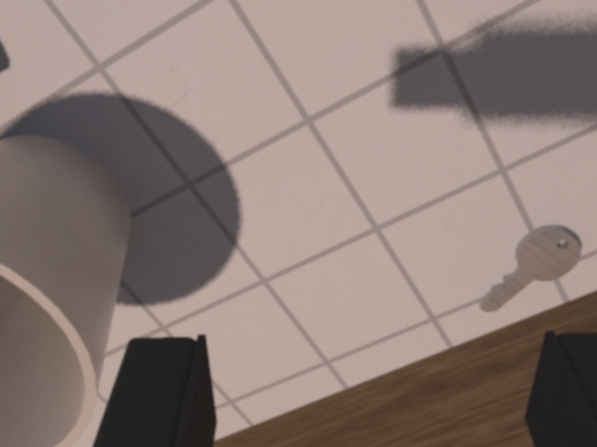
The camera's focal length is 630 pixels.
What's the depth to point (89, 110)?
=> 8.3 inches.
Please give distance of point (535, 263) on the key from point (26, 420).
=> 7 inches.
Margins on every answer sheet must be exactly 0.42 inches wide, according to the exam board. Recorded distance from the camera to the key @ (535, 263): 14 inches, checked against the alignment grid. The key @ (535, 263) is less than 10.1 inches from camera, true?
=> No.
